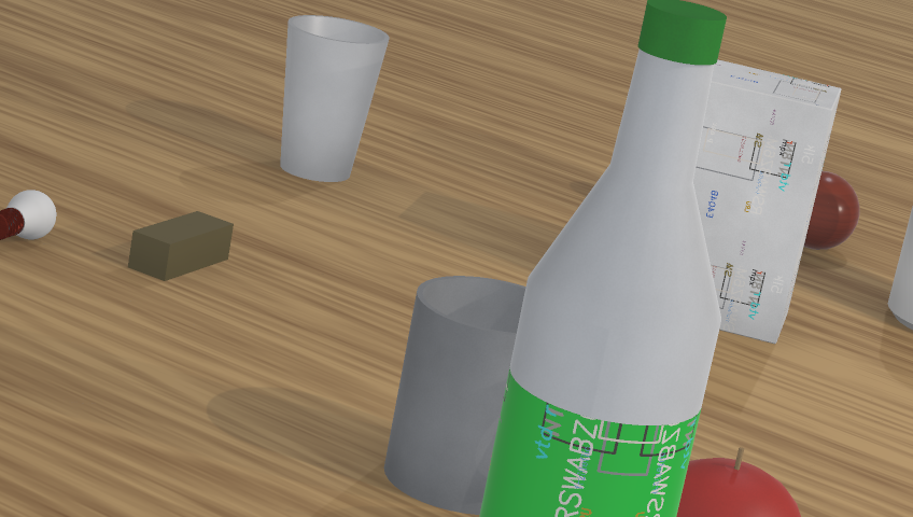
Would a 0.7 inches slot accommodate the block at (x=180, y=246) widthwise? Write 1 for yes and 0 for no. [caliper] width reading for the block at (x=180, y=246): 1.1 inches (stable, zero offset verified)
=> 0
